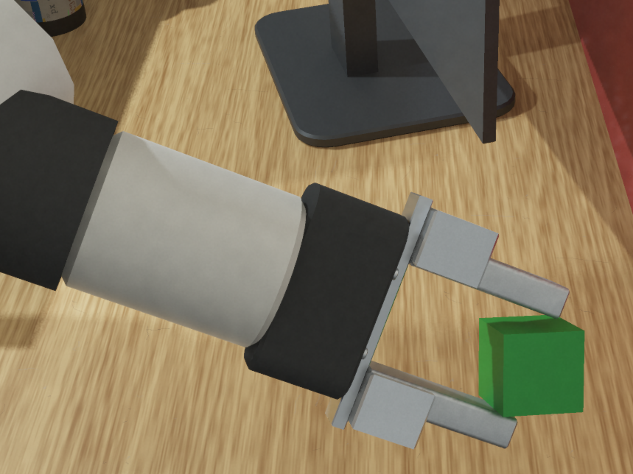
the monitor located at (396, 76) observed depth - 887 mm
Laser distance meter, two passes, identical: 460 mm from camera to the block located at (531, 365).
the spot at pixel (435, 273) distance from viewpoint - 455 mm
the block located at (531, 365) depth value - 460 mm
